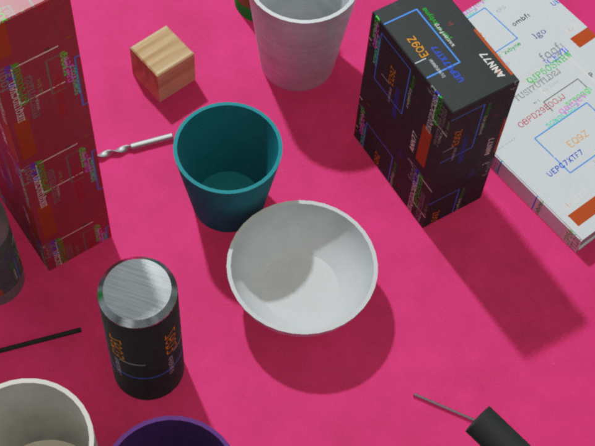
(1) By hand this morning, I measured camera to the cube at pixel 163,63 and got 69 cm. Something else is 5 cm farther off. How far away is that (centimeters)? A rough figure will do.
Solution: Going by the figure you gave, it's 74 cm.
